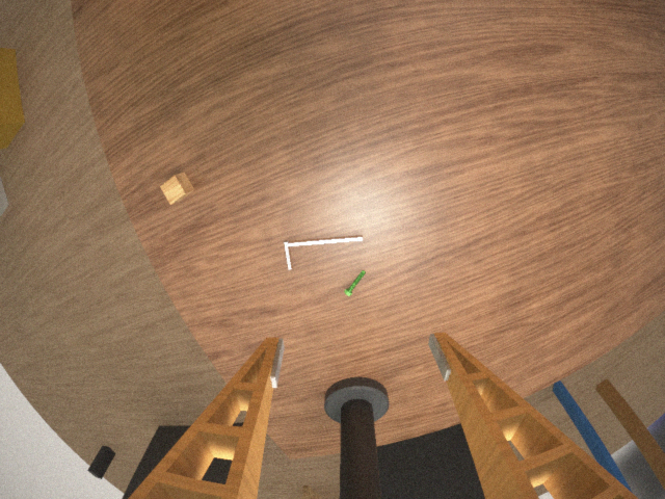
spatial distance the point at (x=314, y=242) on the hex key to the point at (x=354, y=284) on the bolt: 62 mm
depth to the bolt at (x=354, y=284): 314 mm
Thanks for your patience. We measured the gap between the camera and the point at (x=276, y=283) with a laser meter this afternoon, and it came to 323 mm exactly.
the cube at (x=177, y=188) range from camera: 265 mm
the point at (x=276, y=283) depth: 323 mm
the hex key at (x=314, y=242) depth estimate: 299 mm
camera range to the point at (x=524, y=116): 249 mm
